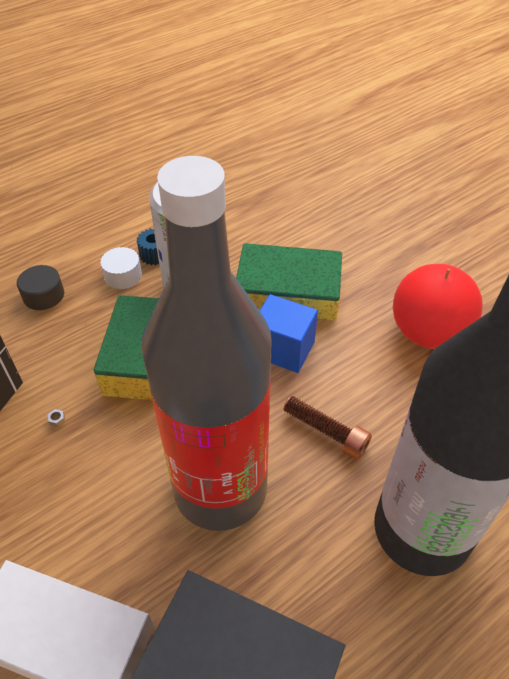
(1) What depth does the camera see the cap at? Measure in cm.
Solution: 64.8 cm
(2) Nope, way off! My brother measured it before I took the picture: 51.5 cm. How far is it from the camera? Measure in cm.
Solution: 51.5 cm
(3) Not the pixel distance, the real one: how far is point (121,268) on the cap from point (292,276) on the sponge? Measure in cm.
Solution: 13.7 cm
